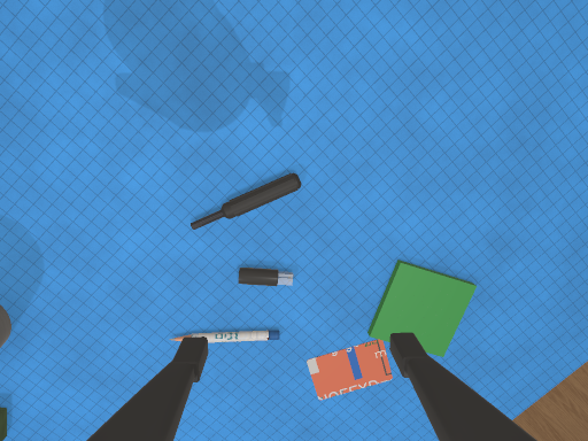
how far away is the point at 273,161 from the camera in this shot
0.379m.
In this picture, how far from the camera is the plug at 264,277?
0.392m.
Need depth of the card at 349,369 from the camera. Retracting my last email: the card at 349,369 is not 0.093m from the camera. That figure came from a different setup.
0.44m.
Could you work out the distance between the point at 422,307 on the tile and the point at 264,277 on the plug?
0.167m.
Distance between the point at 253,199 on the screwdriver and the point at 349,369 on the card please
0.219m.
